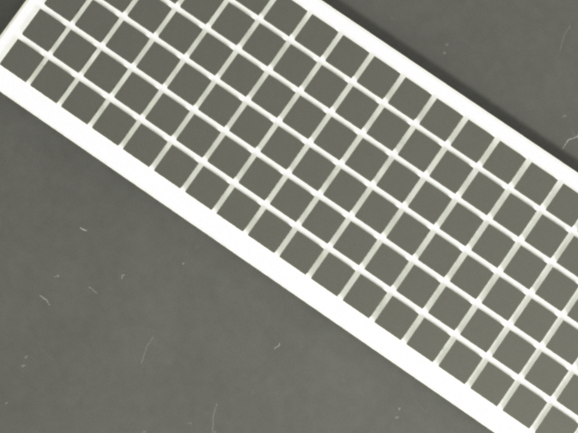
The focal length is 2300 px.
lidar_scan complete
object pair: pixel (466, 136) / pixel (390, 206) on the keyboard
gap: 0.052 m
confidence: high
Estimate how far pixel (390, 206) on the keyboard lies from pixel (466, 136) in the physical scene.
0.052 m
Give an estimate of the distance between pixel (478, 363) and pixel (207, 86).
I get 0.194 m.
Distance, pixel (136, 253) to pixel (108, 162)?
I get 0.048 m.
